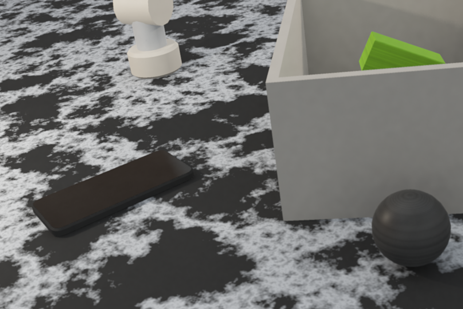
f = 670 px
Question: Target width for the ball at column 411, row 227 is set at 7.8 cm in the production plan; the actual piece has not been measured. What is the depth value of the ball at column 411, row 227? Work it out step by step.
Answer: Physical span ≈ 5.2 cm
Opposite edges: (371, 227), (450, 227)
Apparent span = 450 - 371 = 79 px
Depth = focal length · physical span / apparent span = 670 · 5.2 / 79 = 44.1 cm
